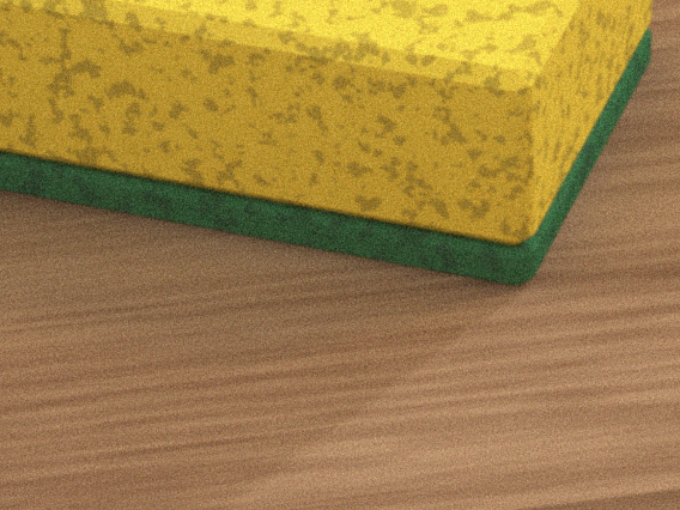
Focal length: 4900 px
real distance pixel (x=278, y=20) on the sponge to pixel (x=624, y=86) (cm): 6
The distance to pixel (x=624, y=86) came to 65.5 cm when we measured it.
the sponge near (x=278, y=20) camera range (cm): 61.9
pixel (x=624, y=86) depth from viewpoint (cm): 65.5
